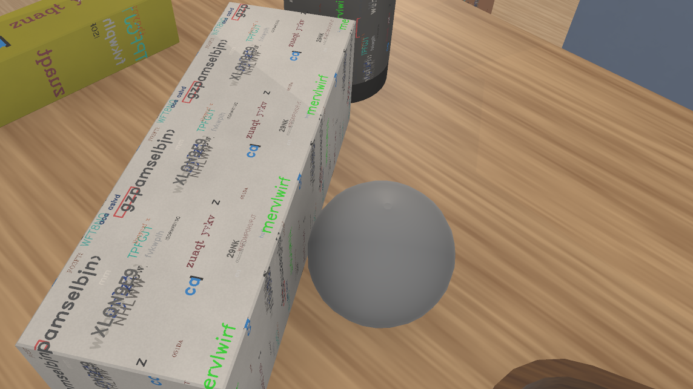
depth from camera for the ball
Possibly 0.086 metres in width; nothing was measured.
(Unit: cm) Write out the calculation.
Actual size ~ 6.3 cm
Edge pixels: (308, 254), (455, 254)
Size in pixels = 455 - 308 = 147 px
Focal length ~ 590 px
Distance from the camera = focal length * actual size / size in pixels = 590 * 6.3 / 147 = 25.3 cm
